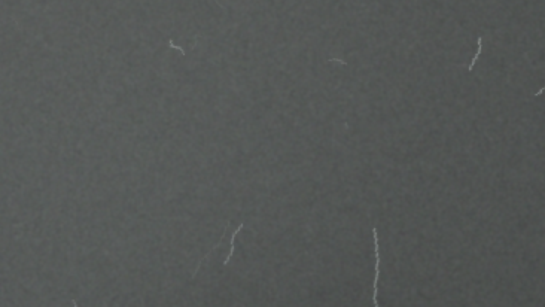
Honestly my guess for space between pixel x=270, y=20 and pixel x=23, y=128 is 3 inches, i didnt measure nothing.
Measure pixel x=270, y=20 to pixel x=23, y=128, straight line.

3.3 inches

